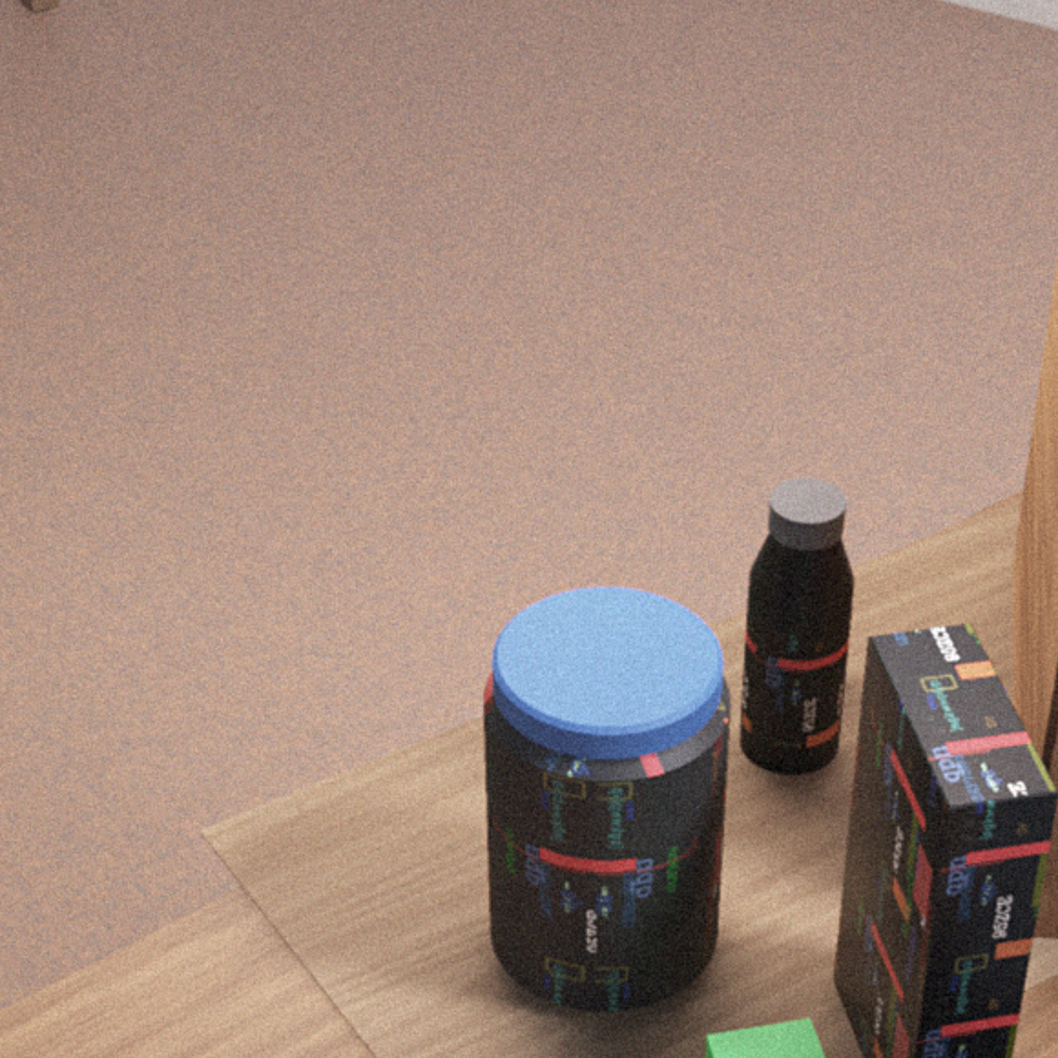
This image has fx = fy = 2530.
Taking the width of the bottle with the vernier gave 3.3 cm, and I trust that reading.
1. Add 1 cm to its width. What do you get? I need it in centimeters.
4.3
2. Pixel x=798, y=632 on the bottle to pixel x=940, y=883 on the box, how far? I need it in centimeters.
17.4
